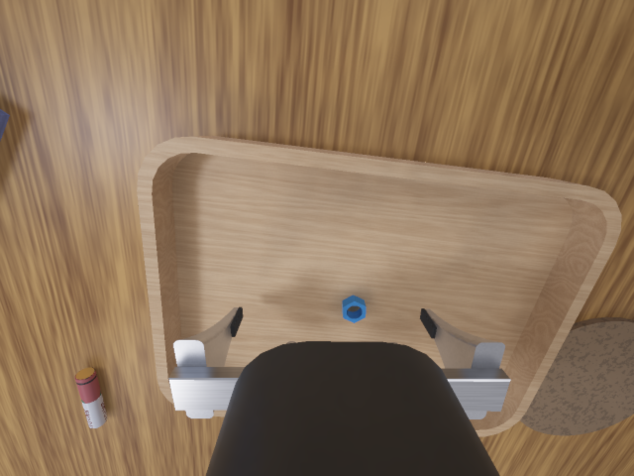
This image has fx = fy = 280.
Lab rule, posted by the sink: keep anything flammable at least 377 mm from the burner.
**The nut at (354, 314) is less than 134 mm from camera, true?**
nope

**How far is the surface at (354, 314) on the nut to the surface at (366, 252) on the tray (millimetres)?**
39 mm

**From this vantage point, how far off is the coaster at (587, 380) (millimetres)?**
186 mm

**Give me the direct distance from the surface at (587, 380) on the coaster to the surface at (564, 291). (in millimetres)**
89 mm

